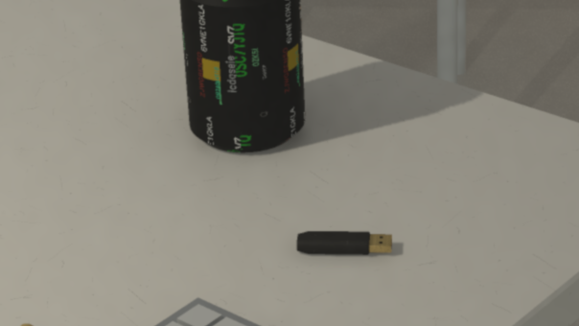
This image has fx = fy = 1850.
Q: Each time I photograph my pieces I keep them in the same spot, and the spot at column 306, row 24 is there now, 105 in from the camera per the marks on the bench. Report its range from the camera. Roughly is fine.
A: 105 in.
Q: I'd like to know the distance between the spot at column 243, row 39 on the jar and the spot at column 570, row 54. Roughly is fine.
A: 67 in.
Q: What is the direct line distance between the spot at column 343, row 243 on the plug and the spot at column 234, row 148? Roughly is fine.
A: 4 in.
